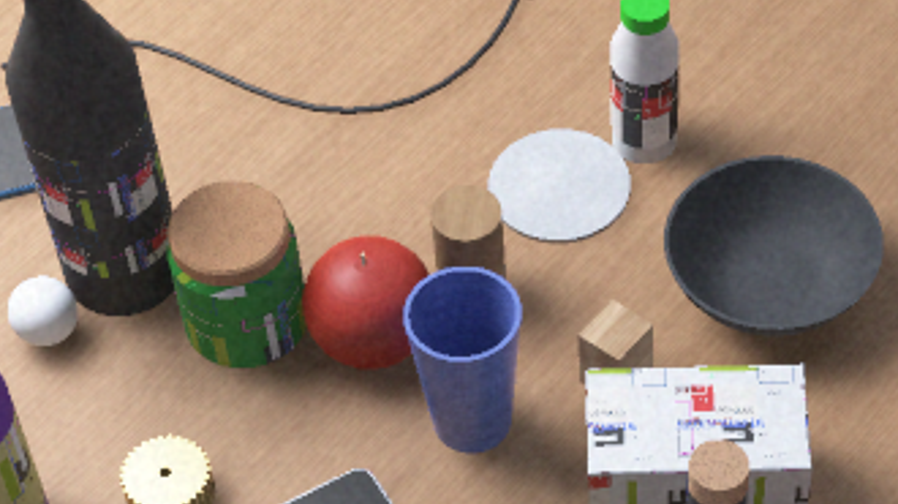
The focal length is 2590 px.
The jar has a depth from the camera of 1.52 m.
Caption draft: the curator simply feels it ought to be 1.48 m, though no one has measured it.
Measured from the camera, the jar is 1.52 m away.
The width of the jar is 0.08 m.
